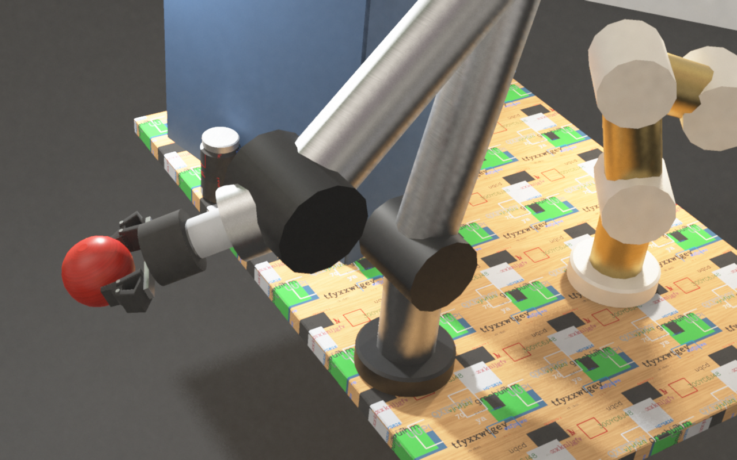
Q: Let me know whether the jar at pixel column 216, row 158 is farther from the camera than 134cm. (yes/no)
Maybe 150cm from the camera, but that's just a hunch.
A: Yes
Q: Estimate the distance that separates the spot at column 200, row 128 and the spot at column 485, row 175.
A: Approx. 48cm
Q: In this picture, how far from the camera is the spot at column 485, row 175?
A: Approx. 205cm
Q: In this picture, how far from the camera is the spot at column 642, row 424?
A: Approx. 160cm
